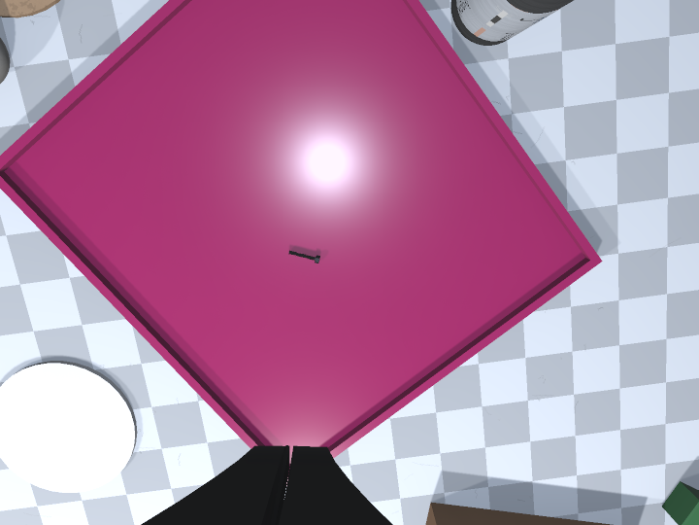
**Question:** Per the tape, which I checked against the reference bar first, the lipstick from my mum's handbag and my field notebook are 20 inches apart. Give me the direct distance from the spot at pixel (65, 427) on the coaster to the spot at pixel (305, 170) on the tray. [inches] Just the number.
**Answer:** 9.7

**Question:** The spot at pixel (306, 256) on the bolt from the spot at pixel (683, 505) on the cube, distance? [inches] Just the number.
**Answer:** 12.9

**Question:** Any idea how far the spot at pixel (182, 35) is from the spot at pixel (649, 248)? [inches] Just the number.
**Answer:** 13

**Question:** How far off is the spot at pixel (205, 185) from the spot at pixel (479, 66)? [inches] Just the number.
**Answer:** 7.3

